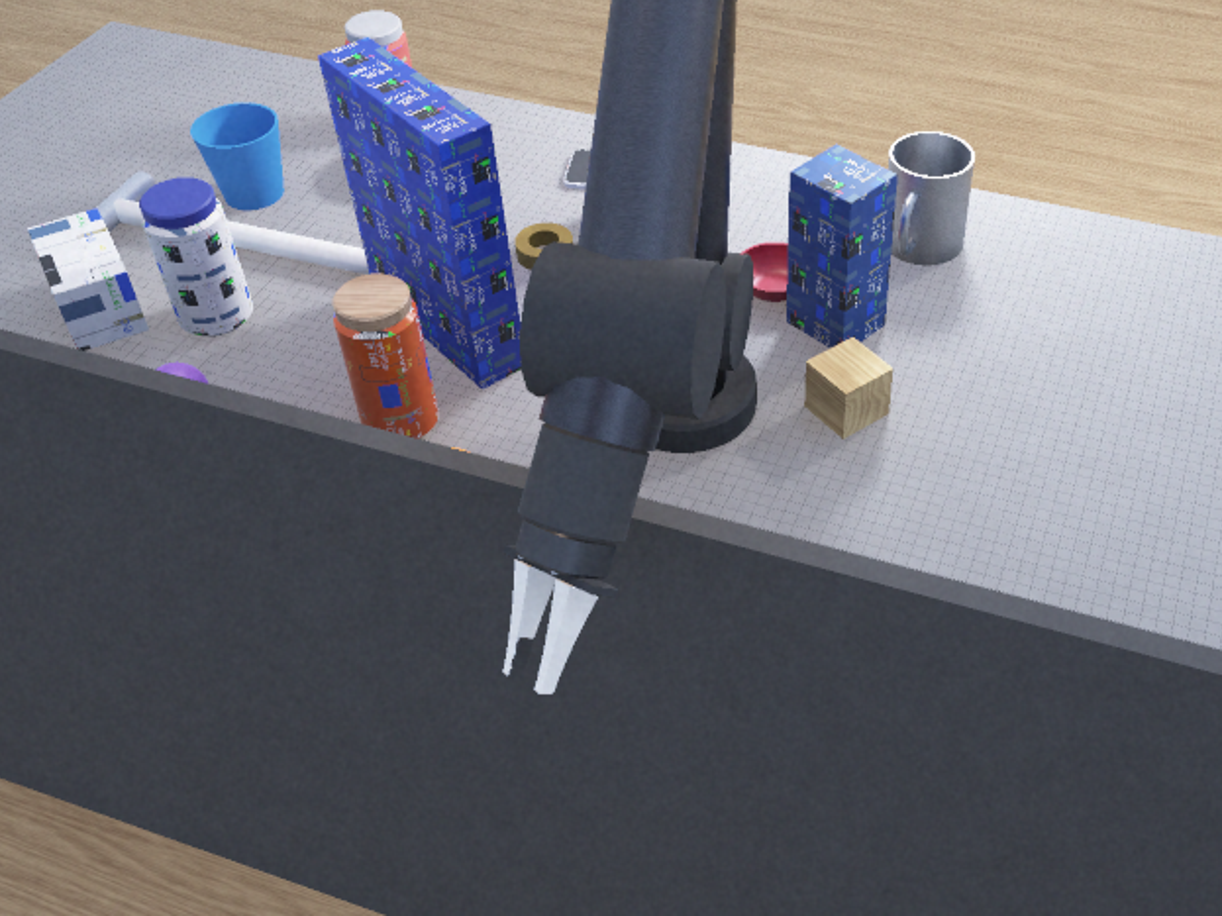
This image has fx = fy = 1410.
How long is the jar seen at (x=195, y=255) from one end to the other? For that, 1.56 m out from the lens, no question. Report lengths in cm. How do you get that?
Depth ≈ 156.0 cm, as given
Opposite edges: (170, 179), (221, 333)
Span in pixels = √((221 - 170)² + (333 - 179)²) = 162 px
True span = depth × span in pixels / focal length = 156.0 × 162 / 1410 = 17.9 cm
